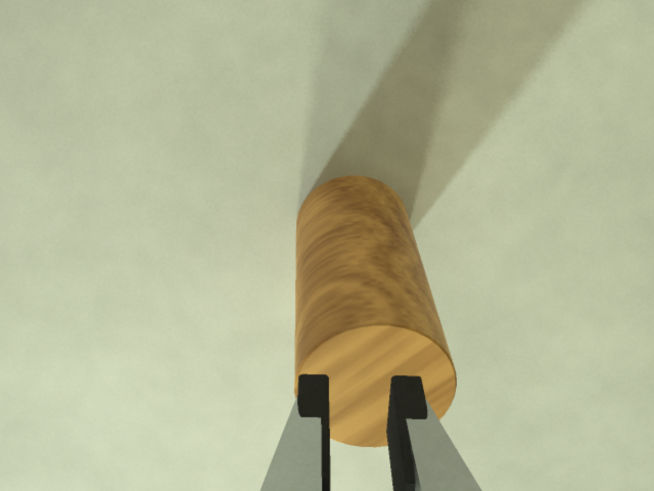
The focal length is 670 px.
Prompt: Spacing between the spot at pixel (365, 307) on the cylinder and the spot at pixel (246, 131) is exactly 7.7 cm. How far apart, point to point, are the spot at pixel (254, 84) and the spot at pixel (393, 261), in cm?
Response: 6.7

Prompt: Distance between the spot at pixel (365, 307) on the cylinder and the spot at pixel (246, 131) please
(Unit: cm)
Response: 7.7

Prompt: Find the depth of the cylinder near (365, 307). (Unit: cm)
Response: 14.3

